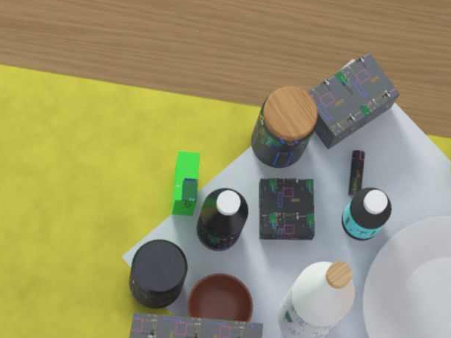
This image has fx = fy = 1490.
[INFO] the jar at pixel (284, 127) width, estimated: 0.08 metres
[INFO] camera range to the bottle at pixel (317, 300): 1.85 metres
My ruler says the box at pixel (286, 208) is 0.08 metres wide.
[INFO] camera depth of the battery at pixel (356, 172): 2.21 metres
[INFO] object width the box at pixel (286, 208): 0.08 metres
